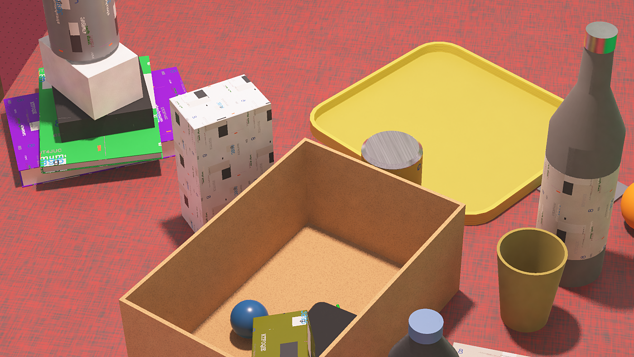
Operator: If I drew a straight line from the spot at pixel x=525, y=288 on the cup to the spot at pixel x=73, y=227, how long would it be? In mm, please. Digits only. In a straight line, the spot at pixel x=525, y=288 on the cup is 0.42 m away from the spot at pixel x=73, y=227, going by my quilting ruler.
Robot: 420
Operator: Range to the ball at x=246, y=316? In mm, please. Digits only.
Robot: 1017
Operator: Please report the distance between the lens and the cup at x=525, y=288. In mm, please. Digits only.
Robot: 1002
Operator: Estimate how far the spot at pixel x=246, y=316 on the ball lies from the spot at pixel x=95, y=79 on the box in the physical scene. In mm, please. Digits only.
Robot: 292
